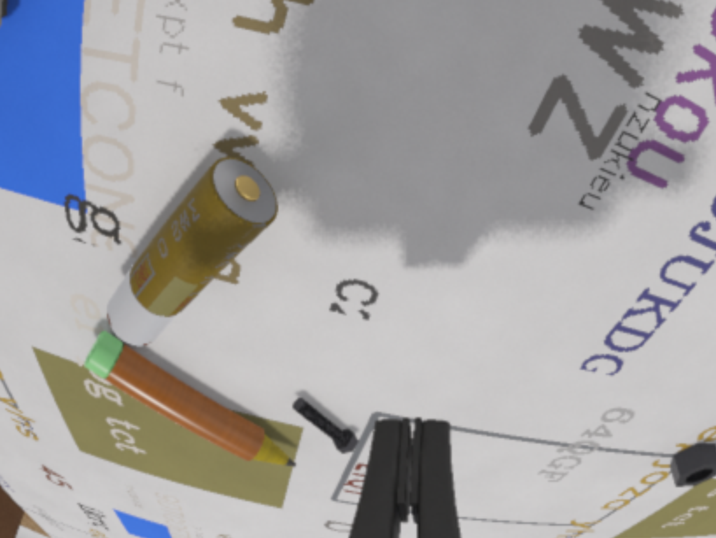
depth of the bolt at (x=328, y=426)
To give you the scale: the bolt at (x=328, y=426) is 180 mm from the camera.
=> 180 mm.
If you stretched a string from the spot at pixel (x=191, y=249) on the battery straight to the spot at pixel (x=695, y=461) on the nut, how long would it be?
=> 227 mm.
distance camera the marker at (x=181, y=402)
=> 172 mm.
